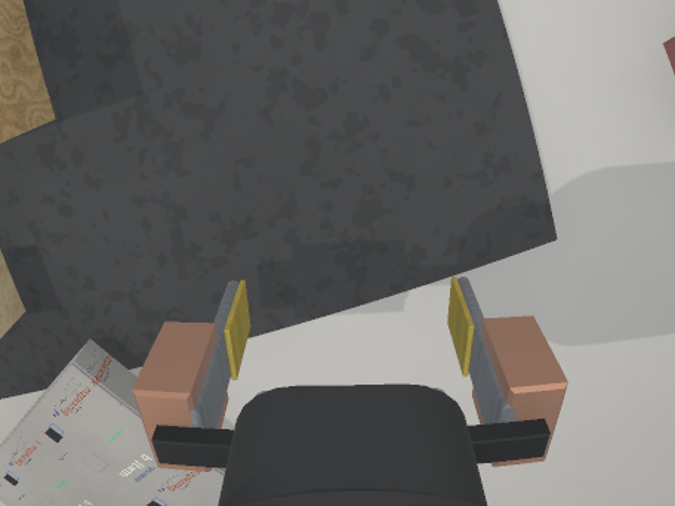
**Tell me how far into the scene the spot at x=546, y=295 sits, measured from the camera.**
18.7 cm

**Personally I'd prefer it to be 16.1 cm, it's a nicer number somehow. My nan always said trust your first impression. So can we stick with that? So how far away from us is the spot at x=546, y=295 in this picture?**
18.7 cm

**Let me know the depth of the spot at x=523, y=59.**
15.2 cm

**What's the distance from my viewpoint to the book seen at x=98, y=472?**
20.5 cm

